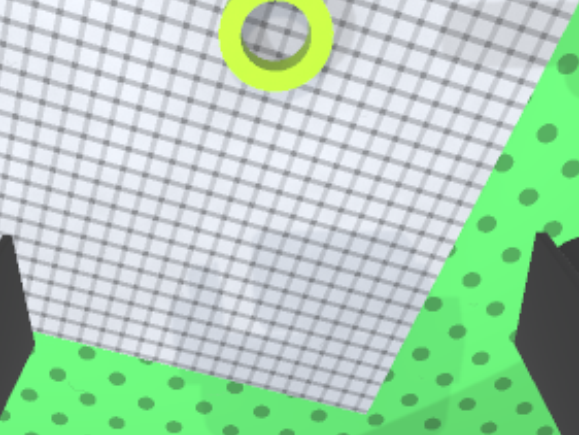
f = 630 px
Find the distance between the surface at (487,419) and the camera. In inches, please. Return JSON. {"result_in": 16.6}
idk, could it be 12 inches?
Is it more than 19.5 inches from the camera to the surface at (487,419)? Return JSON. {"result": false}
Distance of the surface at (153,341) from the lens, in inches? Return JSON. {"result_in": 14.9}
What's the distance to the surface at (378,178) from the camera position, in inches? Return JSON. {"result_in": 13.1}
